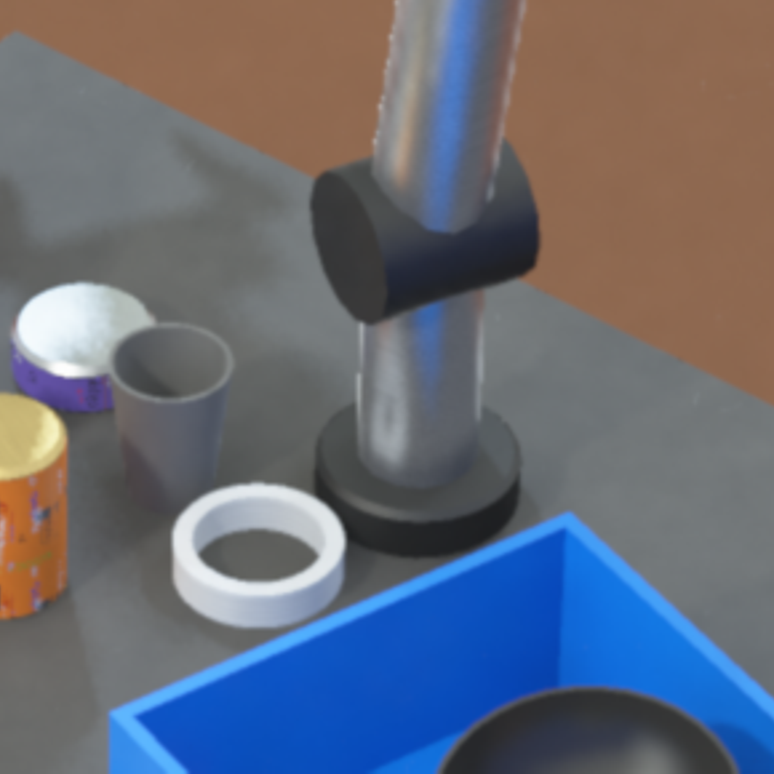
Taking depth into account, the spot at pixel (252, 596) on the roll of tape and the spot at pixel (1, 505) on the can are 0.15 m apart.
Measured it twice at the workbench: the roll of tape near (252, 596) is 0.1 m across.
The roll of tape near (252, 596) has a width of 0.1 m.
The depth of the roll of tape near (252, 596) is 4.16 m.
